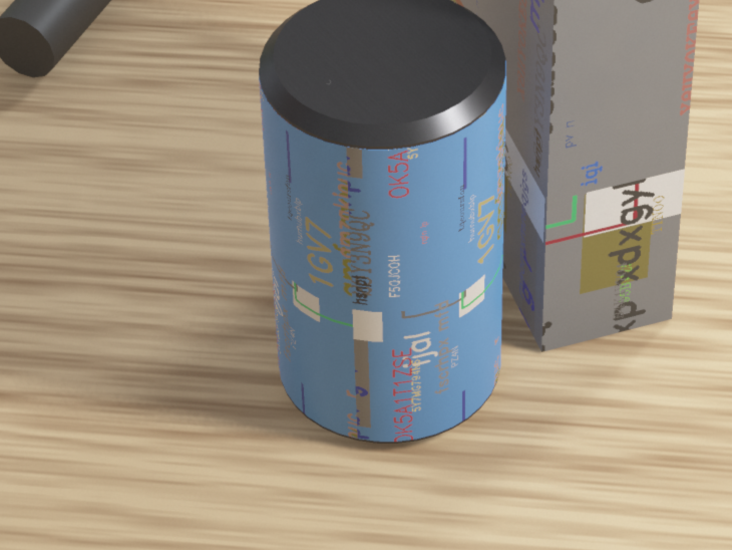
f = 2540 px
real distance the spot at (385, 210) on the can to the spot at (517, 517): 0.11 m
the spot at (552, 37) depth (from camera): 0.68 m
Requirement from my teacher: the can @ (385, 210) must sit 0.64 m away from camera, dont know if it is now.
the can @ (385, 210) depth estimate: 0.67 m
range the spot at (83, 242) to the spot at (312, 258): 0.13 m
